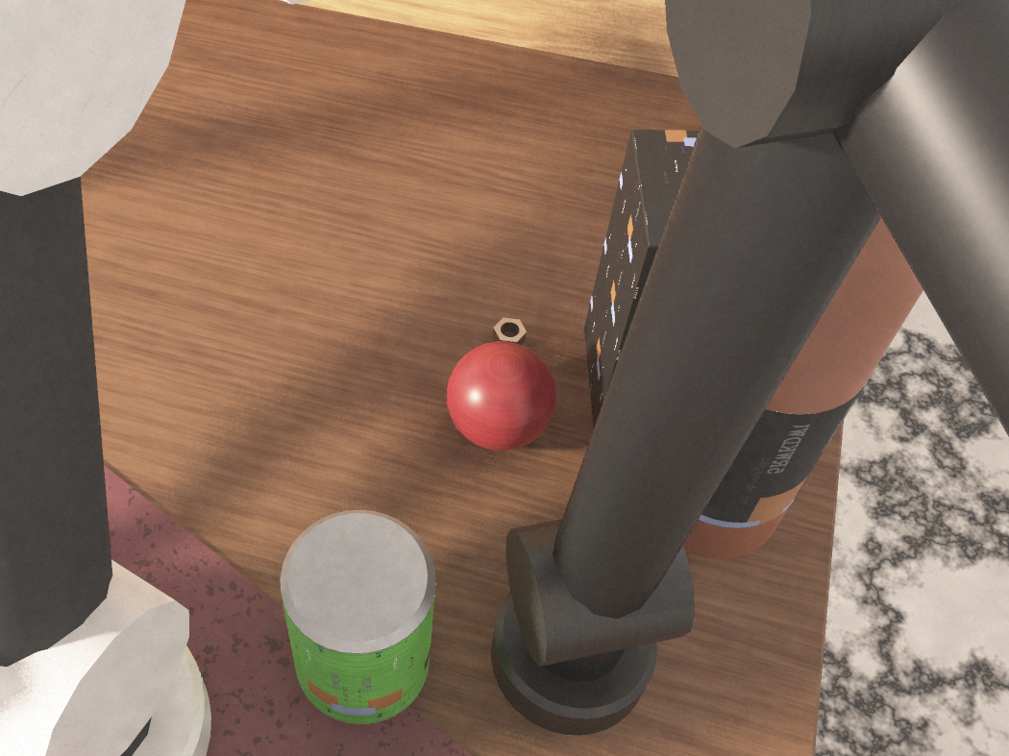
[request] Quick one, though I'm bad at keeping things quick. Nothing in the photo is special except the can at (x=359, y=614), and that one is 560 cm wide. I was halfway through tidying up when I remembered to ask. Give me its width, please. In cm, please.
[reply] Roughly 6.8 cm. The 560 cm figure must have the wrong number or unit.
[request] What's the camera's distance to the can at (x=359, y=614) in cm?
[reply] 50.9 cm
